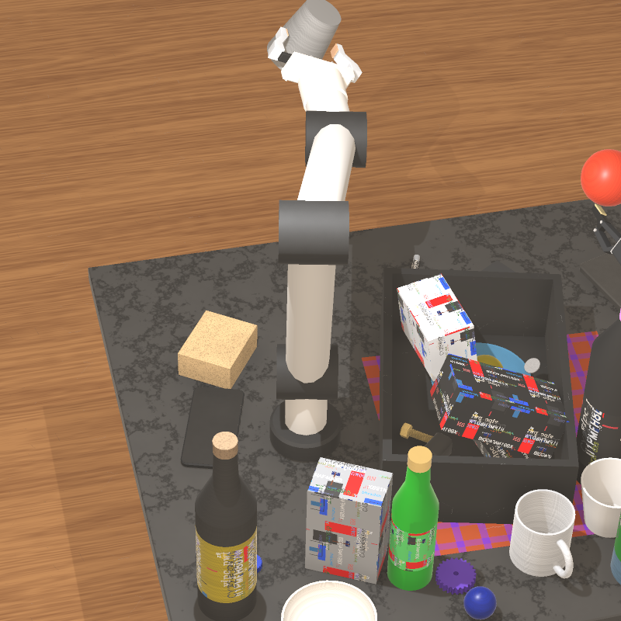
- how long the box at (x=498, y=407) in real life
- Roughly 0.19 m.
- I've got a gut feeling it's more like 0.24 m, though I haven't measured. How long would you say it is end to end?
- Roughly 0.19 m.
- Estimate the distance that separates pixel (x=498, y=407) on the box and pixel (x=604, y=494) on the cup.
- Roughly 0.21 m.
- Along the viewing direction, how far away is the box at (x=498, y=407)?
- Roughly 2.58 m.
